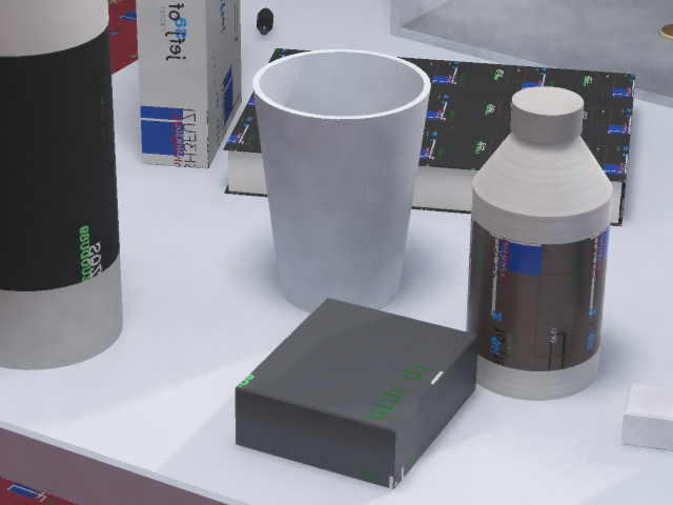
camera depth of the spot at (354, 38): 1.24 metres
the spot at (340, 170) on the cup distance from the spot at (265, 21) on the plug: 0.38 metres
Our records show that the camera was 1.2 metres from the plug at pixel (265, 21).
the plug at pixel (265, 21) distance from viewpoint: 1.2 metres
